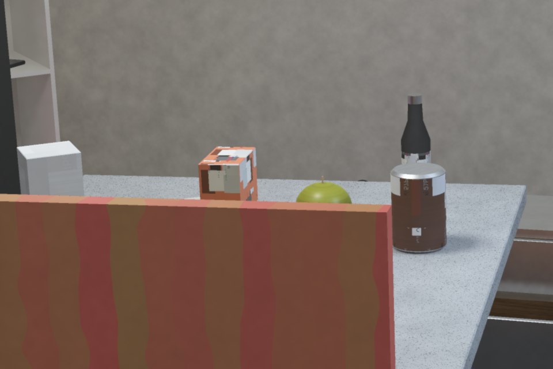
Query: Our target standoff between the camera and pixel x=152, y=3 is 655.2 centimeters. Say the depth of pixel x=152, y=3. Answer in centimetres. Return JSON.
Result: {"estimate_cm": 444.2}
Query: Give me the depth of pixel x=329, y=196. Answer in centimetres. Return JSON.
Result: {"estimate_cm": 210.3}
